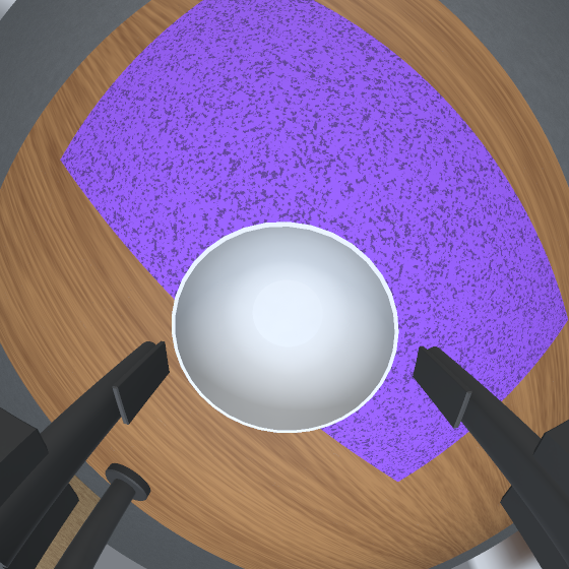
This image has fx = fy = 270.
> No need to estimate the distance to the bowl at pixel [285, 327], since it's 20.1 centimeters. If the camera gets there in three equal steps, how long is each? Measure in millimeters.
67 mm
